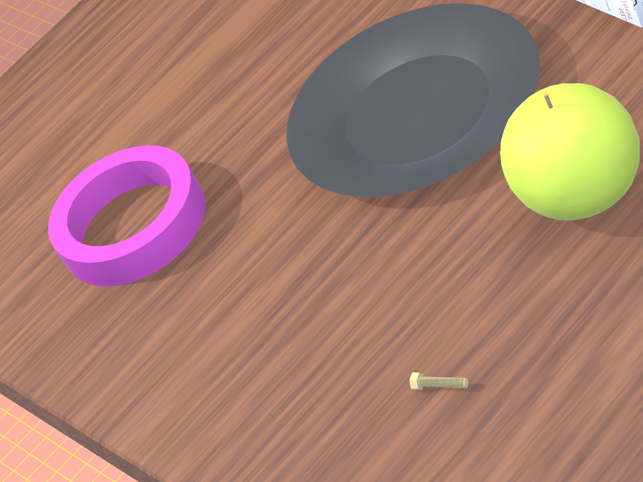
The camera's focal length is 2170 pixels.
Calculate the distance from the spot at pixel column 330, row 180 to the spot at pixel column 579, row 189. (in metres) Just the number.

0.2

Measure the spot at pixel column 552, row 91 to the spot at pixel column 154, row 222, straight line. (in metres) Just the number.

0.29

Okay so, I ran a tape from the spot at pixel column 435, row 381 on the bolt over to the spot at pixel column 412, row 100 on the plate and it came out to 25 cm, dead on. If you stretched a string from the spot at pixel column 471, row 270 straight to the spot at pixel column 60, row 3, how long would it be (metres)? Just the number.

2.03

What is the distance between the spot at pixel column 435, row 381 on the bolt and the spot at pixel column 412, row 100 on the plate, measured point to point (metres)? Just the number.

0.25

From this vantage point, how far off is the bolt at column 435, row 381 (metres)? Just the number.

1.25

